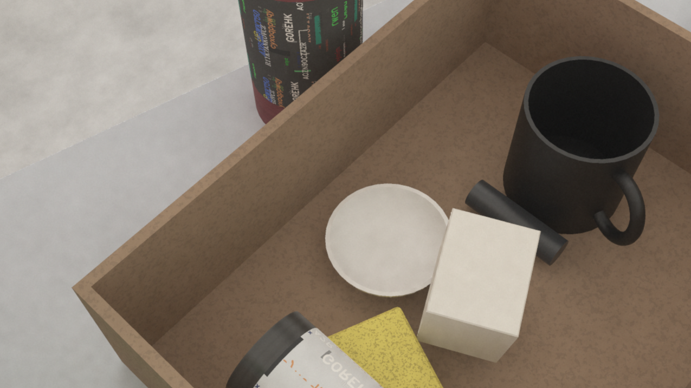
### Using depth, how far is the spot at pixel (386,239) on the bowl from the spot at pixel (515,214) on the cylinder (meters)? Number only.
0.095

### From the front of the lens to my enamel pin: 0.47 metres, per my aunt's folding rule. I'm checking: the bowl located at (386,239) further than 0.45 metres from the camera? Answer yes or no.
Yes

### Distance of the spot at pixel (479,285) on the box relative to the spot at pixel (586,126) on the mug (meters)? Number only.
0.212

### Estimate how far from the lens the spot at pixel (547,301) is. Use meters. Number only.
0.597

